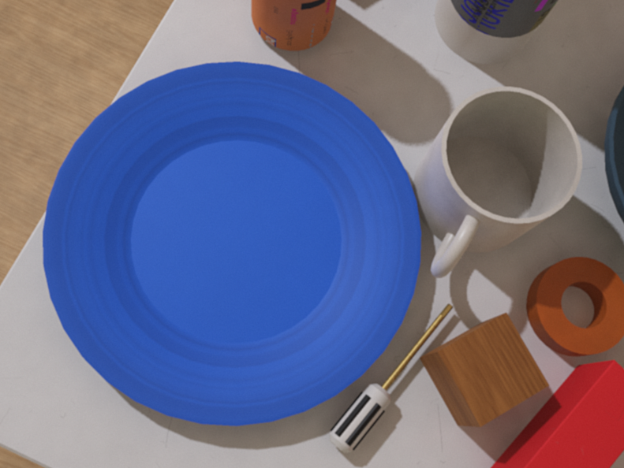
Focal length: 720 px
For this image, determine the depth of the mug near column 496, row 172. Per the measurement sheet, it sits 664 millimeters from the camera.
664 millimeters
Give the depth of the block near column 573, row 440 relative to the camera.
about 546 millimeters
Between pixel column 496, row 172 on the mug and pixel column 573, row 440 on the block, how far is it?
about 249 millimeters
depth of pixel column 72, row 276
about 596 millimeters
